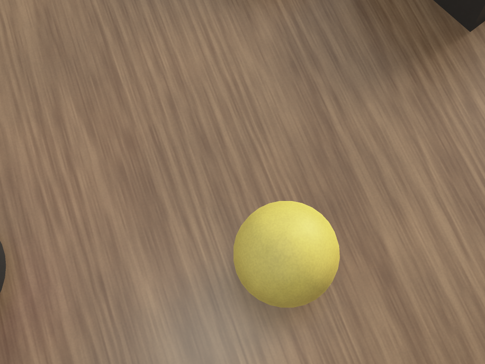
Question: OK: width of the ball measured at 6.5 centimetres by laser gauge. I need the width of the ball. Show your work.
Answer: Physical size: about 6.5 cm (as stated)
Answer: 6.5 cm
